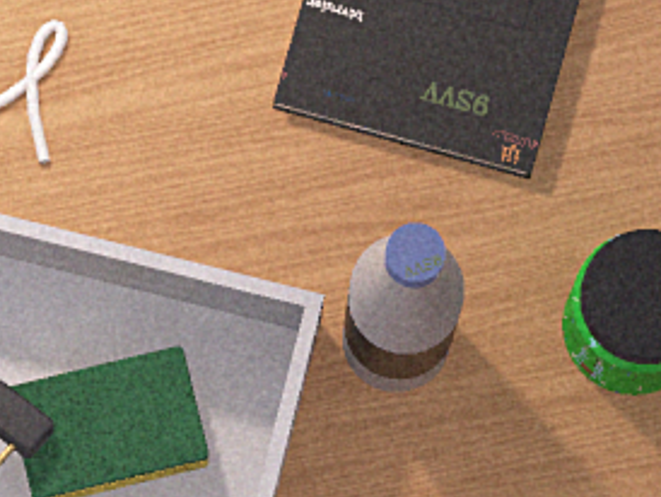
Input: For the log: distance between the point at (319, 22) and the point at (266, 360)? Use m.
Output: 0.2
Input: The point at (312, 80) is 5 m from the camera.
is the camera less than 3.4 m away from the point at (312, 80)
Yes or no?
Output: No.
